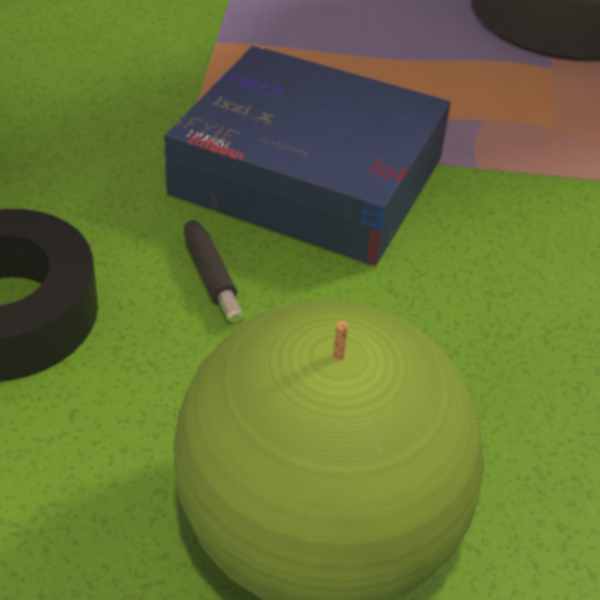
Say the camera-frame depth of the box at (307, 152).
Estimated at 350 mm.
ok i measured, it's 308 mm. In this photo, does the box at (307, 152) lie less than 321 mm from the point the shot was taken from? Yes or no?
Yes
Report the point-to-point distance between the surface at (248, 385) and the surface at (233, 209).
128 mm
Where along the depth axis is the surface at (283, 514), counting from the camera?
The camera is 193 mm from the surface at (283, 514).
